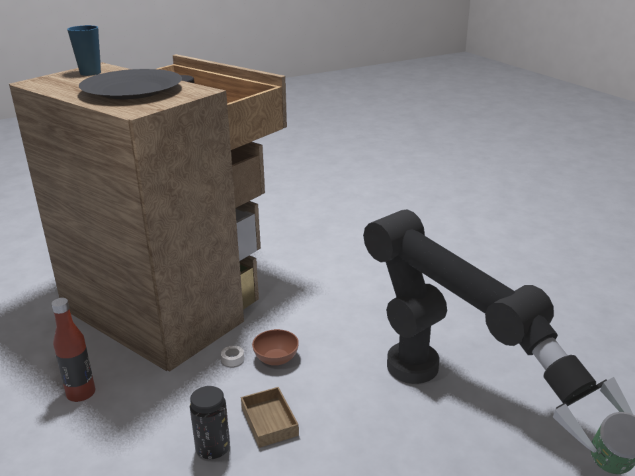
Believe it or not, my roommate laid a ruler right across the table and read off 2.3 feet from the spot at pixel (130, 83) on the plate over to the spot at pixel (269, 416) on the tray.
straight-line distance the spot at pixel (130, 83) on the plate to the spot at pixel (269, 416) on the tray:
2.3 feet
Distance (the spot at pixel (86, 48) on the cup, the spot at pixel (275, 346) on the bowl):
2.4 feet
